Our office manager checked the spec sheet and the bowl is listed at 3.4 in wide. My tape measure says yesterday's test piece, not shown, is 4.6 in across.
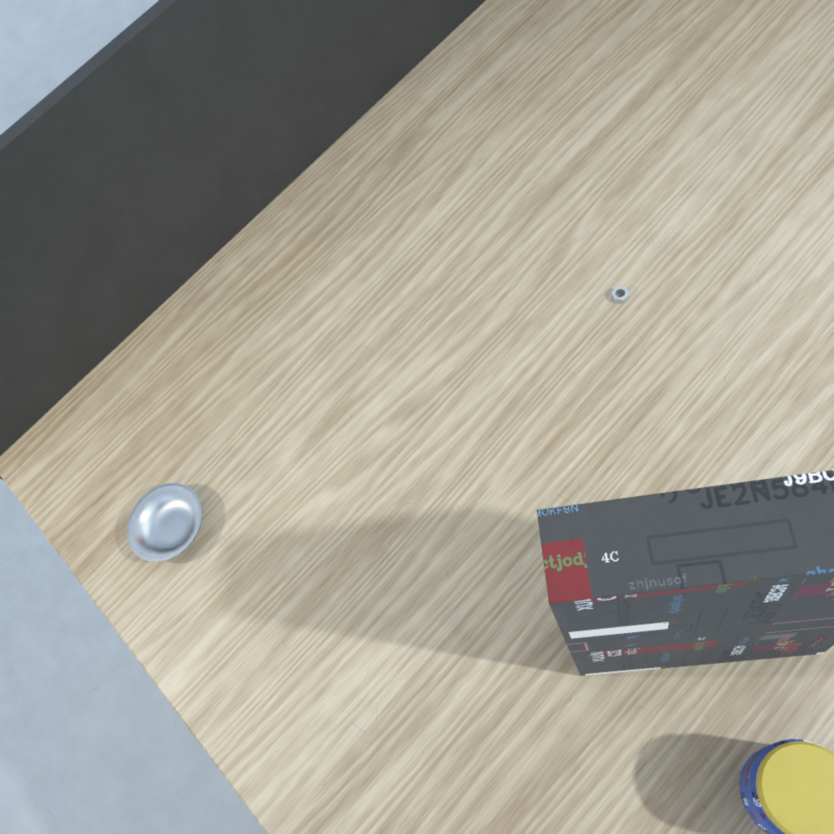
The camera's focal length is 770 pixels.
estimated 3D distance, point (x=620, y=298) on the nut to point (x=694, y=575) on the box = 18 in.
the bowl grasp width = 3.4 in.
